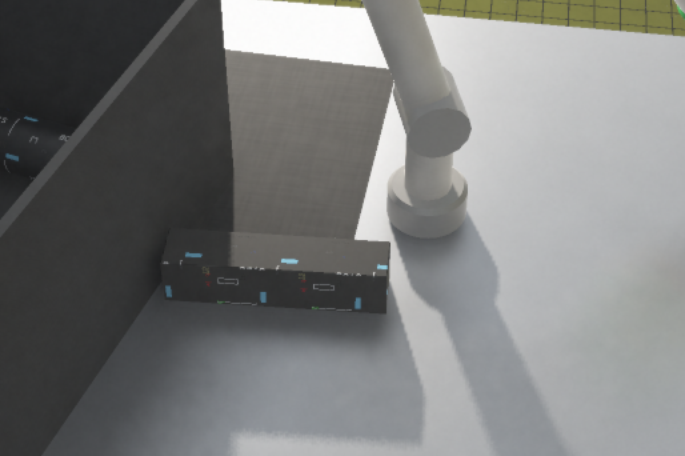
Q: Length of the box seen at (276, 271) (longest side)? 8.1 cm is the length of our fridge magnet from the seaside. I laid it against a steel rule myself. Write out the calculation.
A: Distance from the camera ≈ 114.2 cm
Opposite edges: (160, 263), (387, 277)
Apparent size = √((387 - 160)² + (277 - 263)²) = 227 px
Focal length ≈ 1440 px
True size = distance from the camera · apparent size / focal length = 114.2 · 227 / 1440 = 18.0 cm
